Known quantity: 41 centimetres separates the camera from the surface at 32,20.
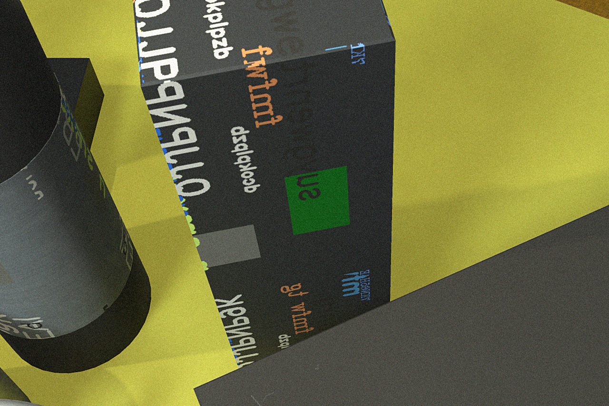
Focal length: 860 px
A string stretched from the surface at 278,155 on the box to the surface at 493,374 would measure 8.9 centimetres.
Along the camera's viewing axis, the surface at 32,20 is 41 centimetres out.
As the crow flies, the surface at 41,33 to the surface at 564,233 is 26.4 centimetres.
